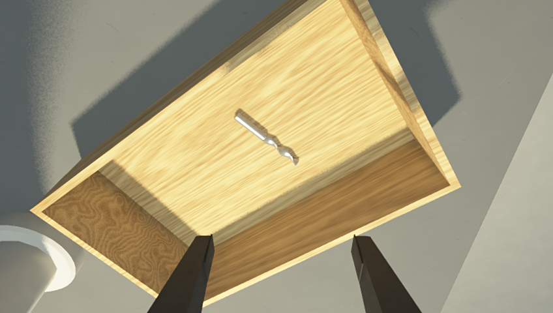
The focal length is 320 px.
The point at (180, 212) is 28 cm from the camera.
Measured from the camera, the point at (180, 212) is 28 cm away.
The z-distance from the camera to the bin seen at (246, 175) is 25.9 cm.
